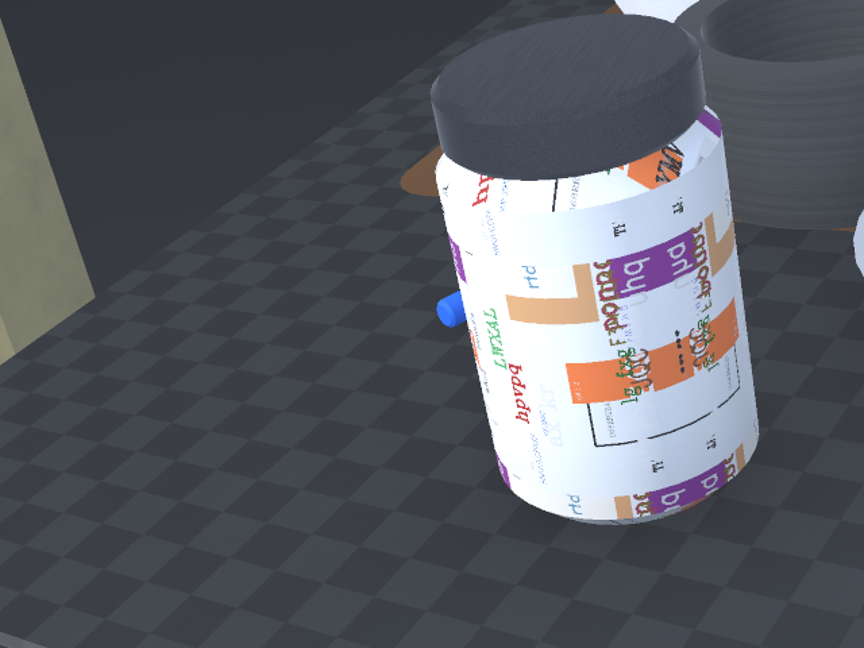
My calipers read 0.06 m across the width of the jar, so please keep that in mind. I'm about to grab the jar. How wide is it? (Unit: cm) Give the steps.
Real size: about 6.0 cm (from the question)
So the width is 6.0 cm.
